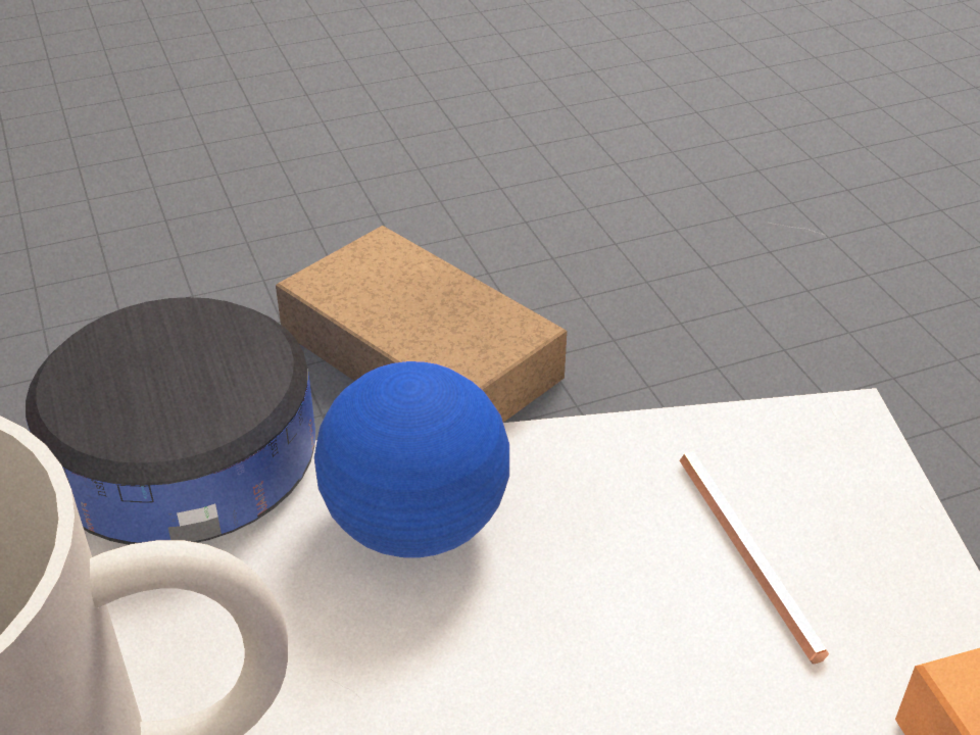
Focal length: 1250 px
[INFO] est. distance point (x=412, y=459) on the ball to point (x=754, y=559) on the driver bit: 0.11 m
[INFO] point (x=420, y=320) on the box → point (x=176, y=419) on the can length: 0.09 m
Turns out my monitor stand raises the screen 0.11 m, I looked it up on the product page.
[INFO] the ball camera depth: 0.34 m
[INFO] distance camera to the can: 0.37 m
